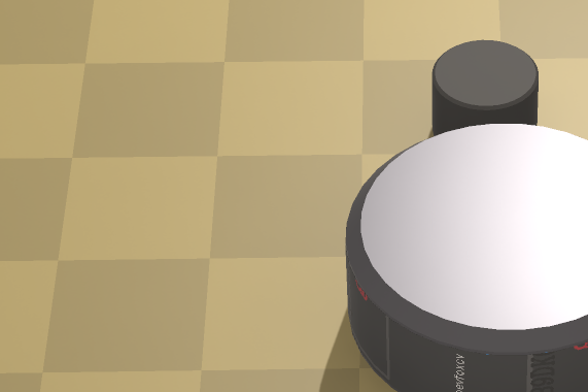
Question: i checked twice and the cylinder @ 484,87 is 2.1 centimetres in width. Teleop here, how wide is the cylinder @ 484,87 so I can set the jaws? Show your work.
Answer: Actual size = 2.1 cm (given)
Answer: 2.1 cm
